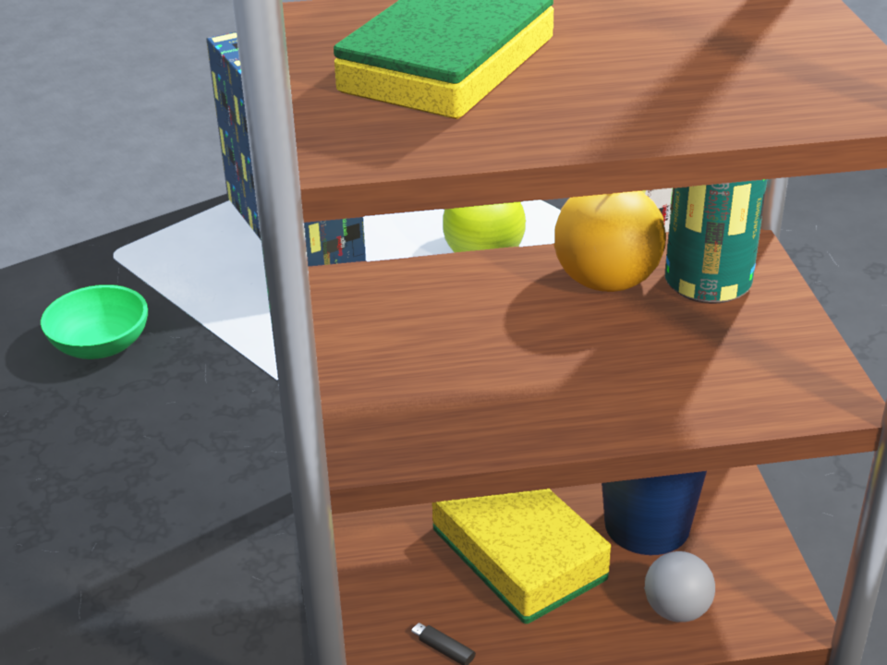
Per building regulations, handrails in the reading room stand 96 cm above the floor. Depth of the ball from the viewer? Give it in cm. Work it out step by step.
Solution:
True size ≈ 4.1 cm
Edge pixels: (645, 586), (714, 586)
Apparent size = 714 − 645 = 69 px
Focal length ≈ 1330 px
Distance = focal length × true size / apparent size = 1330 × 4.1 / 69 = 79.0 cm
